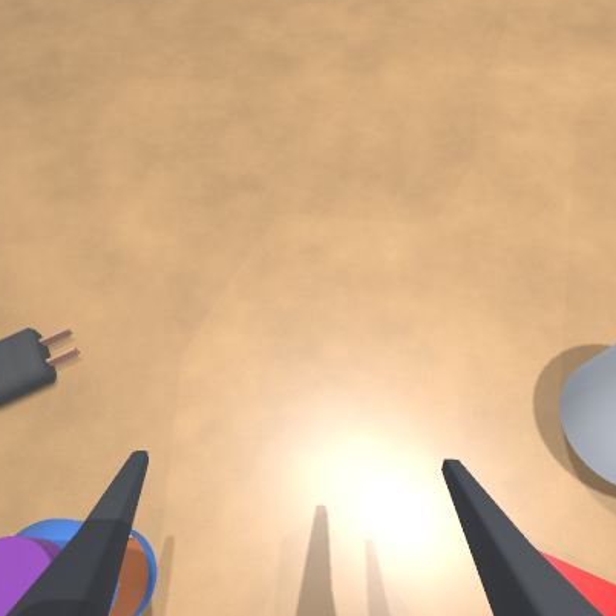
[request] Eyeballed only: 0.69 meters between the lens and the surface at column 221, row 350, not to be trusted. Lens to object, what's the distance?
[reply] 0.259 meters.
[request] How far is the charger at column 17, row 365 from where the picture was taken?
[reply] 0.229 meters.
